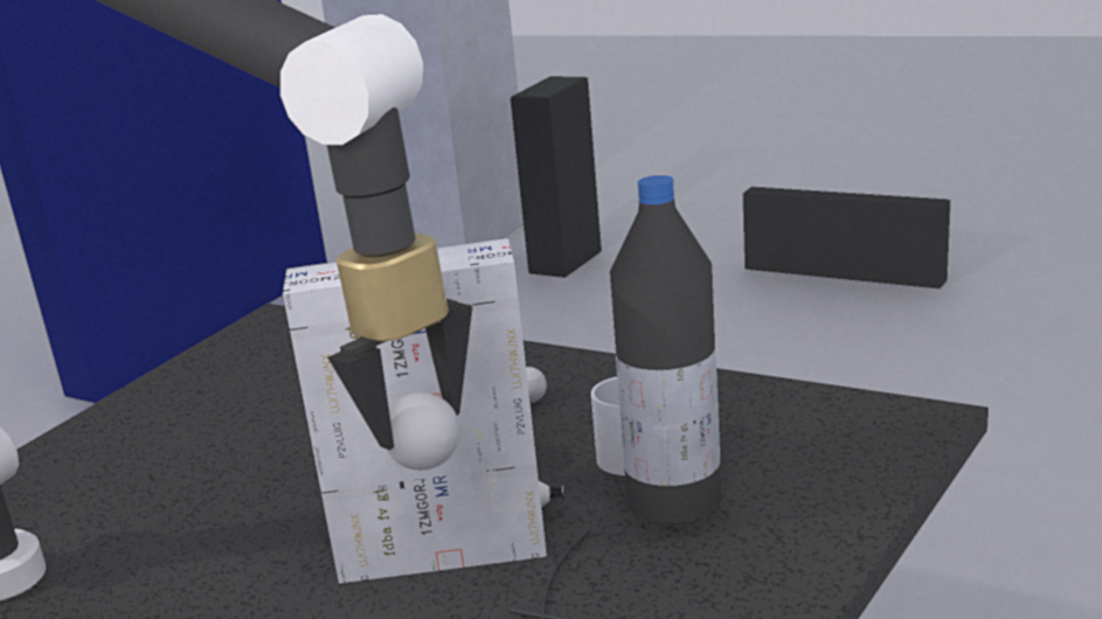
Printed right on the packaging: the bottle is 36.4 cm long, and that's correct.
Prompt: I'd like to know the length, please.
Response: 36.4 cm

